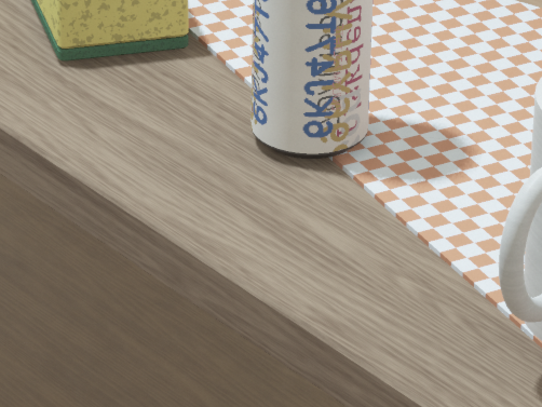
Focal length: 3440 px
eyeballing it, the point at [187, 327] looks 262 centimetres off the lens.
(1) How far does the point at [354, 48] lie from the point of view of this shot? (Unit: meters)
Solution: Somewhere near 1.51 m.
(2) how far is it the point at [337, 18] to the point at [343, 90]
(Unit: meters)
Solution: My estimate is 0.04 m.
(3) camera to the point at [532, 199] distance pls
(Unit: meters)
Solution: Maybe 1.34 m.
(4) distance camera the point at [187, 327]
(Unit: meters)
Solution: About 2.92 m.
